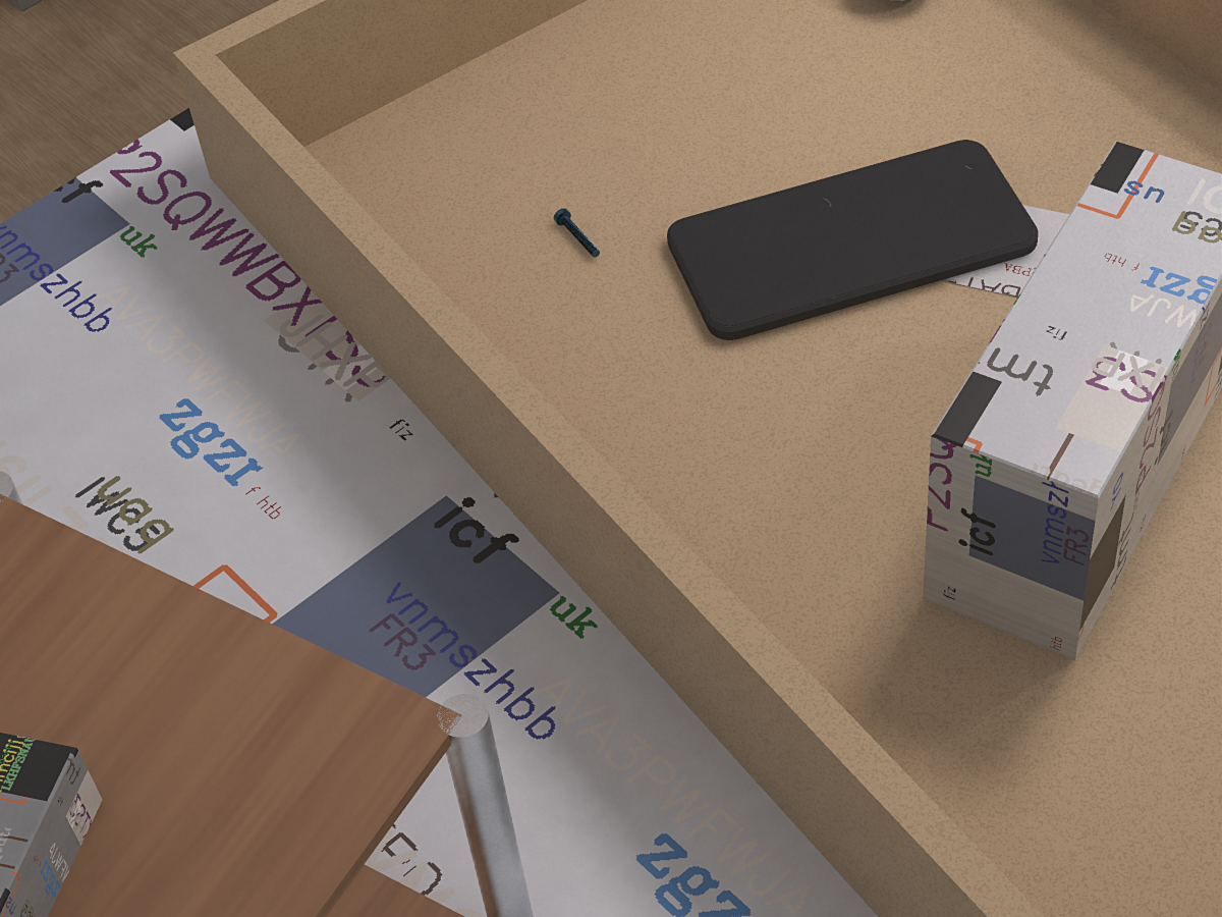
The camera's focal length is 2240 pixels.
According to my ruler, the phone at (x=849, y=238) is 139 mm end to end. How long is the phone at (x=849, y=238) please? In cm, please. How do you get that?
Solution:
True span = 13.9 cm (from the question)
No estimate is needed, so the answer is 13.9 cm.
